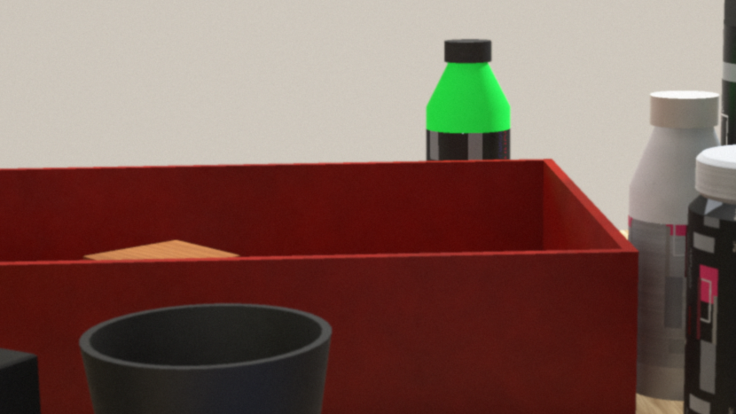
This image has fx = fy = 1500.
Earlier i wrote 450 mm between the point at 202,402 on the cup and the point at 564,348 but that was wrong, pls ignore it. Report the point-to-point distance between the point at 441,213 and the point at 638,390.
226 mm
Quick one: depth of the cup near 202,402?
444 mm
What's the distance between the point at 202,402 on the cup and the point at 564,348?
217 mm
